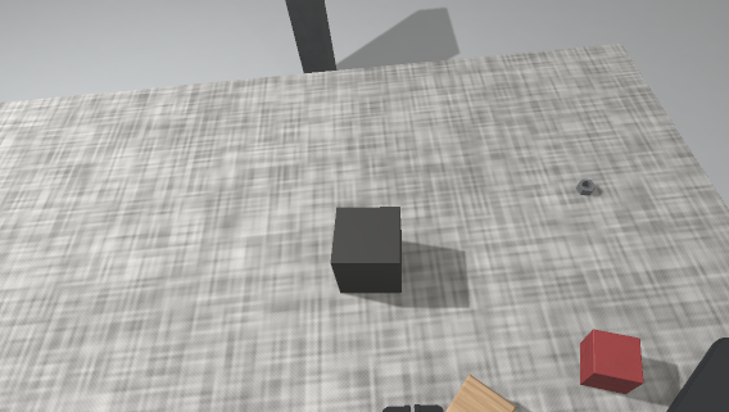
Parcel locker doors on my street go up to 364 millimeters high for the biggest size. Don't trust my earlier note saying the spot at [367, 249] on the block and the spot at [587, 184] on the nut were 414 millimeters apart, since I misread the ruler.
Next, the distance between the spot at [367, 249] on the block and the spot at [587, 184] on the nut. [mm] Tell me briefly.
I get 209 millimeters.
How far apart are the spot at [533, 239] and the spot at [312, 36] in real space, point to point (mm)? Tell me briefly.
approx 1055 millimeters
